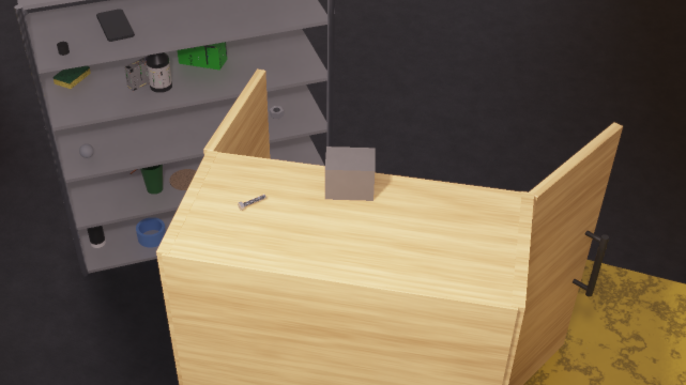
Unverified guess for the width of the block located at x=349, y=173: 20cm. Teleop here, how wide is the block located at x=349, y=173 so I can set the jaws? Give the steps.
Distance from the camera ≈ 115.4 cm
Edge pixels: (324, 173), (373, 174)
Size in the image = √((373 − 324)² + (174 − 173)²) = 49 px
Focal length ≈ 930 px
True size = distance from the camera × size in the image / focal length = 115.4 × 49 / 930 = 6.1 cm
